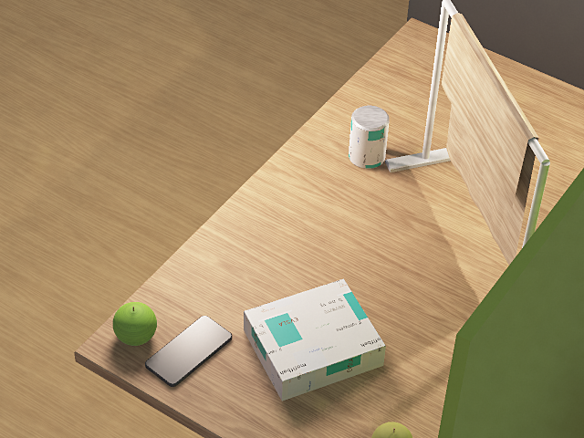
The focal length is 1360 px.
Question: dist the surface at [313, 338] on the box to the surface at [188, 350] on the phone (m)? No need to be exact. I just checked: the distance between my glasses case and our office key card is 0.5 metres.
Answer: Approximately 0.2 metres

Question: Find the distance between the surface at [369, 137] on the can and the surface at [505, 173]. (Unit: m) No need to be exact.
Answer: Approximately 0.4 metres

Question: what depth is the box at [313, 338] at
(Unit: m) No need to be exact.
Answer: Approximately 2.3 metres

